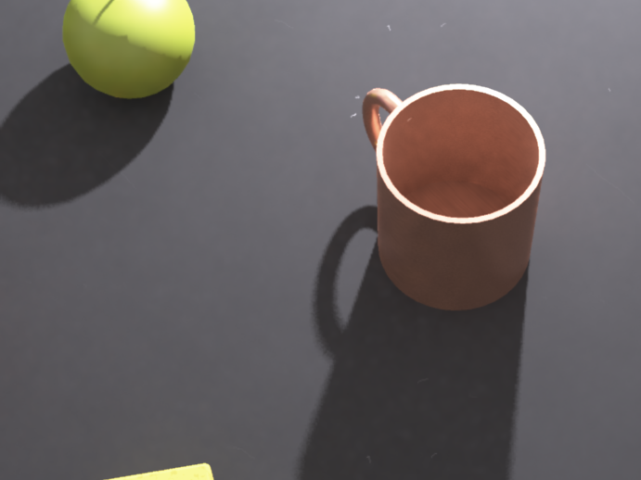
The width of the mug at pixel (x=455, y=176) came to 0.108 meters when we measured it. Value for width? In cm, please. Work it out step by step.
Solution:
Real size = 10.8 cm (as stated)
There's nothing to calculate: the width is 10.8 cm.
